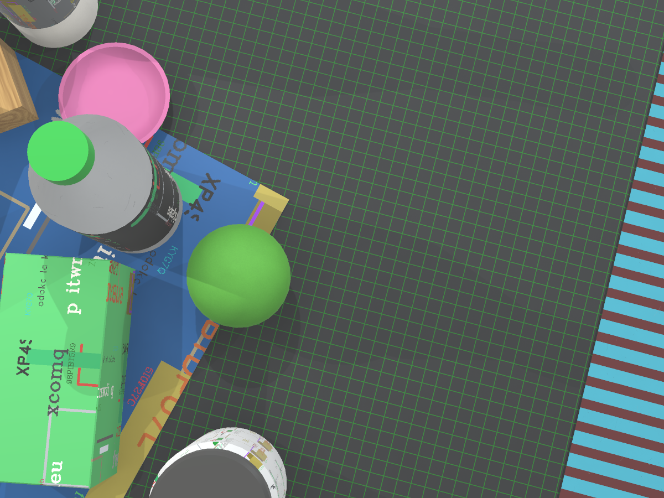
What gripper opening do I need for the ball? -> 65 millimetres
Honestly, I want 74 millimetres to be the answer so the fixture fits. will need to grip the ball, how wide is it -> 65 millimetres
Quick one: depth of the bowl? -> 653 millimetres
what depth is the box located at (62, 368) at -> 566 millimetres
